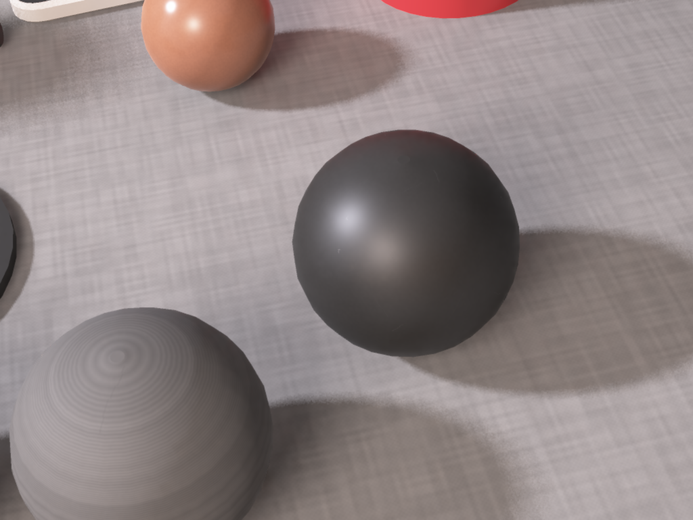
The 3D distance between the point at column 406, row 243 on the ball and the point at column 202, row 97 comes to 14 cm.
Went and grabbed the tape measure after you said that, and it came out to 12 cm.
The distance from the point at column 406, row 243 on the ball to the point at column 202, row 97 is 12 cm.
